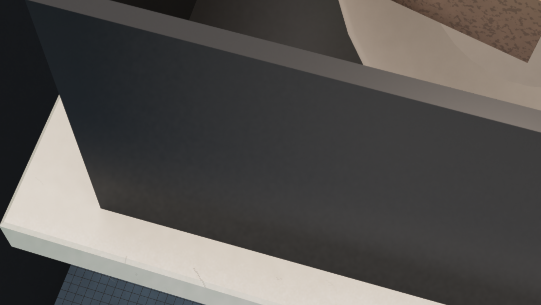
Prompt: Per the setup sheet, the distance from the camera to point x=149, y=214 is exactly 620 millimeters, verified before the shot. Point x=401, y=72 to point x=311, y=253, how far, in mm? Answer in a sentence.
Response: The vector from point x=401, y=72 to point x=311, y=253 has a length of 113 millimeters.

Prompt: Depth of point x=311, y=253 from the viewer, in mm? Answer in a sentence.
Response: The distance between the lens and point x=311, y=253 is 599 millimeters.

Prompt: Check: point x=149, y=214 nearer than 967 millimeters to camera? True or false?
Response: True

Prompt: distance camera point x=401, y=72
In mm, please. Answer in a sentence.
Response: Seen from the camera, point x=401, y=72 lies at a depth of 584 millimeters.

